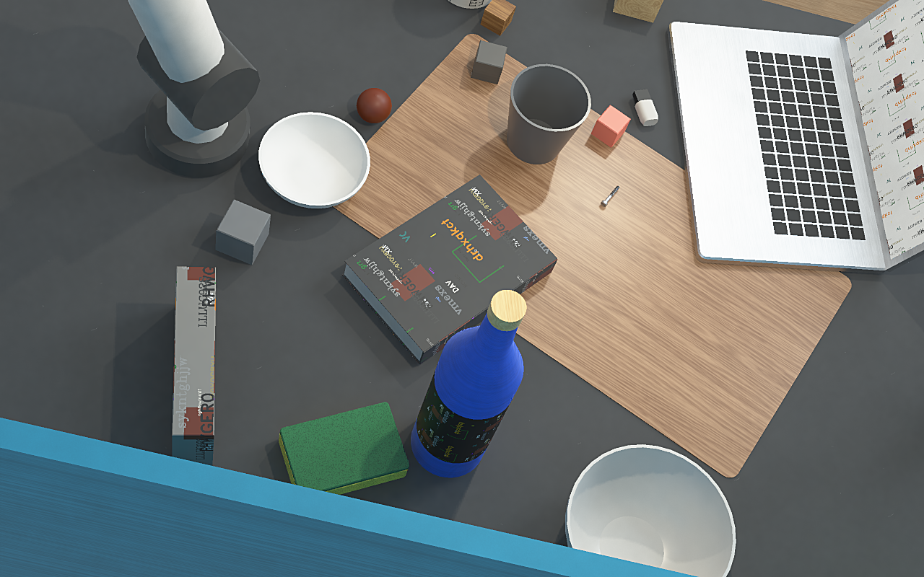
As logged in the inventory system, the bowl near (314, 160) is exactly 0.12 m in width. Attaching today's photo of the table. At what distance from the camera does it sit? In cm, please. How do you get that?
Actual size = 12.0 cm, as given
Endpoints: (259, 160), (369, 160)
Apparent size = 369 - 259 = 110 px
Focal length ≈ 1380 px
Depth = focal length * actual size / apparent size = 1380 * 12.0 / 110 = 150.5 cm
